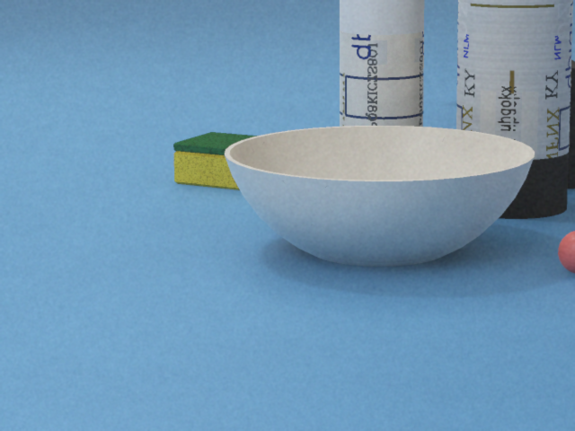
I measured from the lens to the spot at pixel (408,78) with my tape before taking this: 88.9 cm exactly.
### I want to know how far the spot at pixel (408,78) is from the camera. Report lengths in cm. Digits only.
88.9

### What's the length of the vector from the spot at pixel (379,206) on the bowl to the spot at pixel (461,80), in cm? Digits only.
16.3

